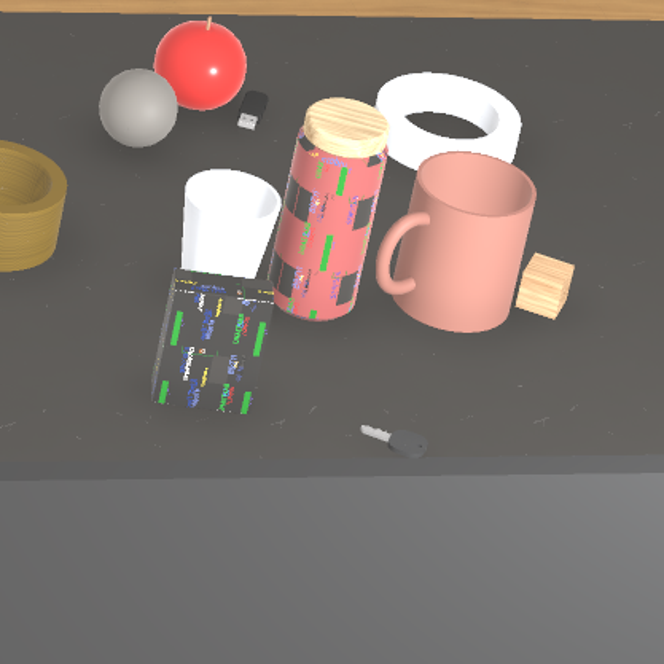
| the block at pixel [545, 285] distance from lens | 4.71 meters |
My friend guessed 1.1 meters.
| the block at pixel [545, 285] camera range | 4.71 meters |
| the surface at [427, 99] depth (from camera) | 4.92 meters |
